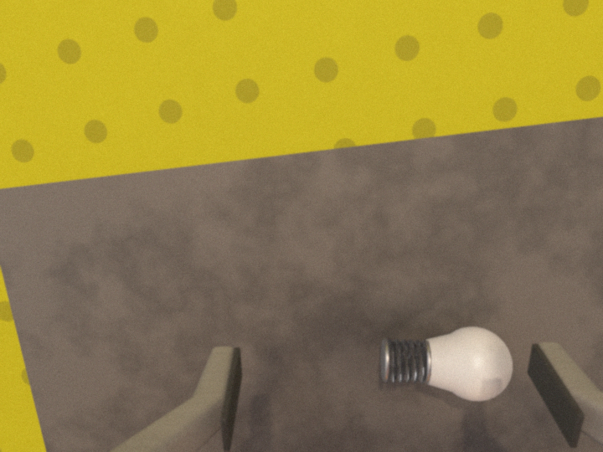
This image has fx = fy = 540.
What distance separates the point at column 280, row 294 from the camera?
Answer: 8.7 inches
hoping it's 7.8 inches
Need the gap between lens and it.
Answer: 8.7 inches
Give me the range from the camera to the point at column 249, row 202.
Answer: 8.4 inches
